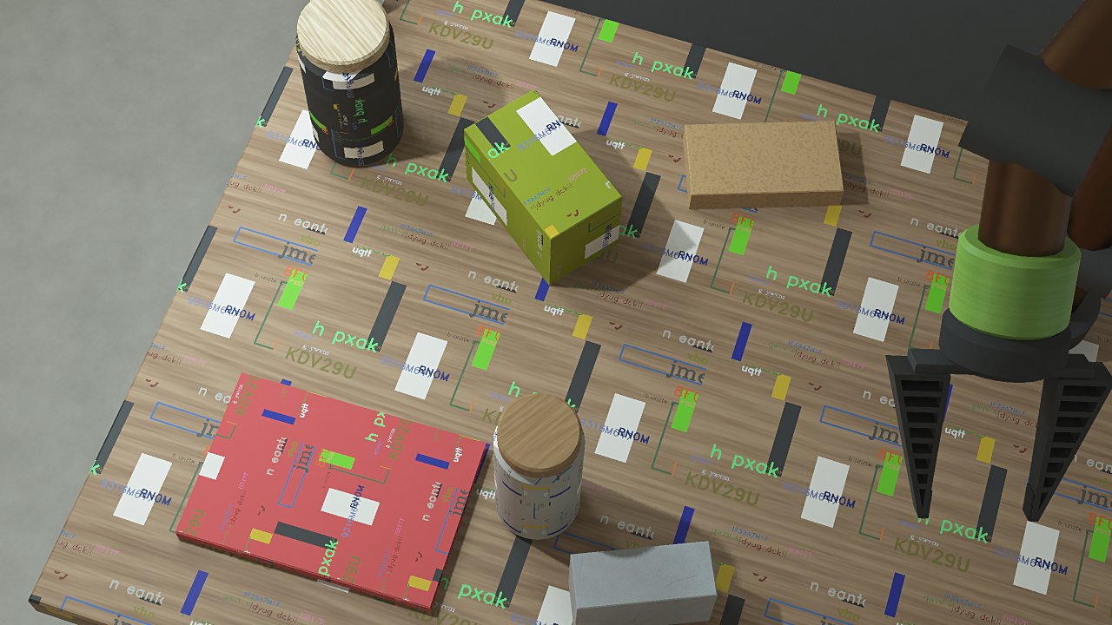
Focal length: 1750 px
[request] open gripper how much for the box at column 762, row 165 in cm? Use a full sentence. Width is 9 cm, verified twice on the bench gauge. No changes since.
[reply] In reality, the box at column 762, row 165 is 9 cm wide.
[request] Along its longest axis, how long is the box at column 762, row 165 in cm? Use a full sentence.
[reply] Along its longest axis, the box at column 762, row 165 measures 16 cm.
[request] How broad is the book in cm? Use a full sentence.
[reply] The book measures 17 cm across.
